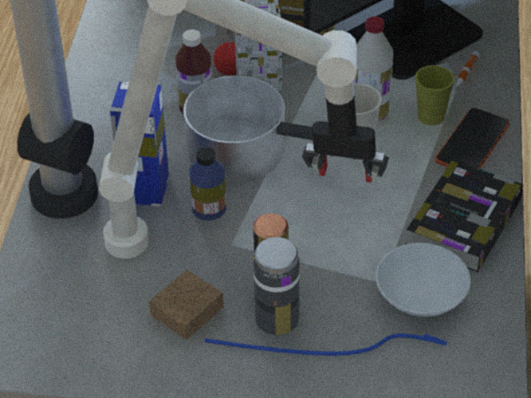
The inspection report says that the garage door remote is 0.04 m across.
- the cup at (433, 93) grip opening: 0.06 m
